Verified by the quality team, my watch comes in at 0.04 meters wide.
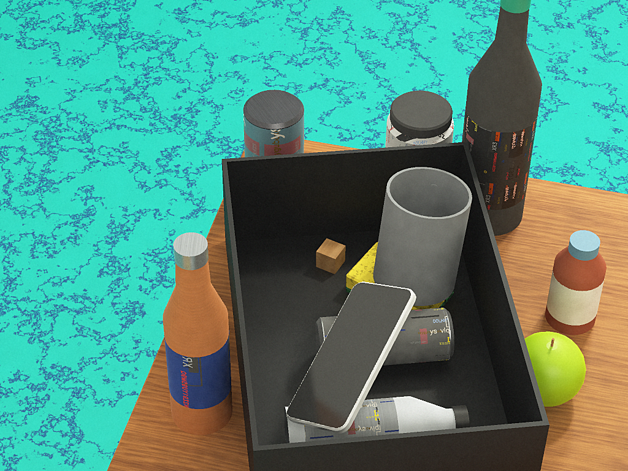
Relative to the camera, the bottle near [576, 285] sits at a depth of 1.47 meters.
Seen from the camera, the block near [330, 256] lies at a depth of 1.57 meters.
